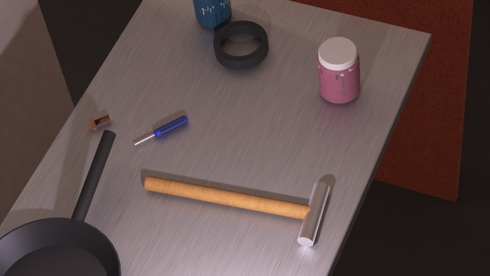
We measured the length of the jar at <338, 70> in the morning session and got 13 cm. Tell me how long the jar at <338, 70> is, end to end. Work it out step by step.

Real size ≈ 13.0 cm (from the question)
So the length is 13.0 cm.
